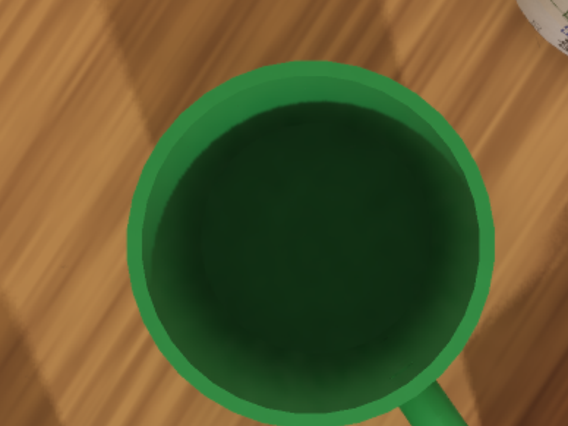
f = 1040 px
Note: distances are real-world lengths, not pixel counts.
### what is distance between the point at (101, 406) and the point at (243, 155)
about 0.084 m

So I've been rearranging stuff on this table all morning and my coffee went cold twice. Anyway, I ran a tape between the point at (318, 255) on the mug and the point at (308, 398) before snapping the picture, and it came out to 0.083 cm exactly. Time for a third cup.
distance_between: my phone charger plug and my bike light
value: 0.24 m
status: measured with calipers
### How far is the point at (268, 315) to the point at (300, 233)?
about 0.025 m

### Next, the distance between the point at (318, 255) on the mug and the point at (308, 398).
I think there's been a mix-up: it looks like 0.083 m, not 0.083 cm.

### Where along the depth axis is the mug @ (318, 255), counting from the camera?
about 0.301 m

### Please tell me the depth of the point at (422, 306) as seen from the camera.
about 0.273 m

